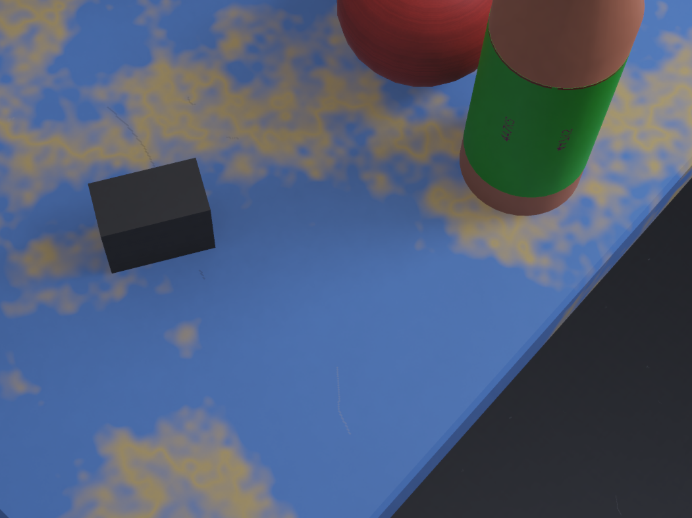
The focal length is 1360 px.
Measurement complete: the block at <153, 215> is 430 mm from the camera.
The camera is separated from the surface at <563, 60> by 380 mm.
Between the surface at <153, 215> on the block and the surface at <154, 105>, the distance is 65 mm.
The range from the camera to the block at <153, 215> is 430 mm.
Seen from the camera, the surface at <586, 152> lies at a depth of 441 mm.
